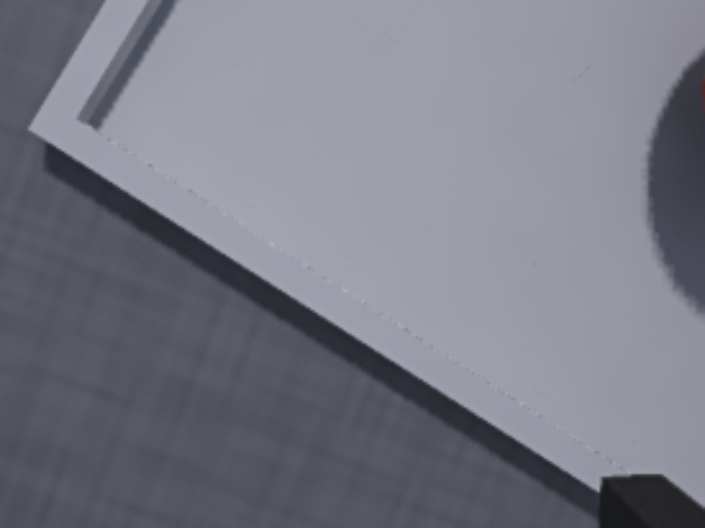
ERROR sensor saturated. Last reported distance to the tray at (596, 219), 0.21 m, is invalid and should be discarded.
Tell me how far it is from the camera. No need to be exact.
approx. 0.2 m

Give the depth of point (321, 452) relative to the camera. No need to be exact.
approx. 0.2 m

